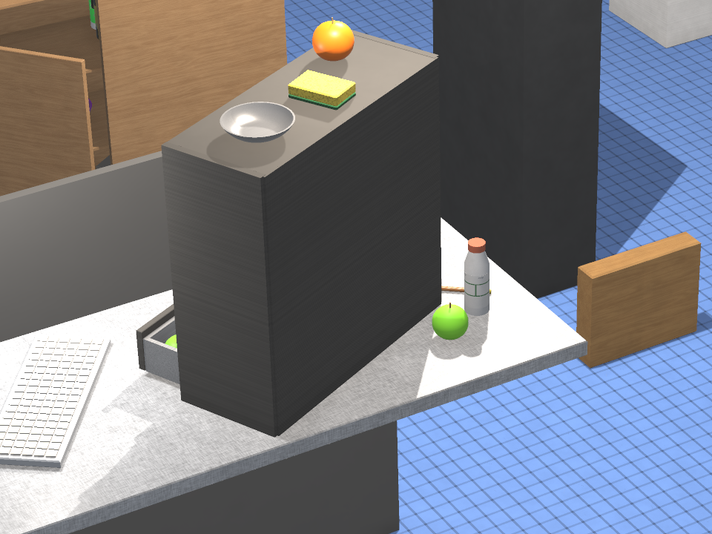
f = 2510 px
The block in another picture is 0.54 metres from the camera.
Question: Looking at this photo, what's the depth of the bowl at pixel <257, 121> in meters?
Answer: ~3.91 metres

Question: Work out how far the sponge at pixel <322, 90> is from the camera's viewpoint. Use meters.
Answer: ~3.95 metres

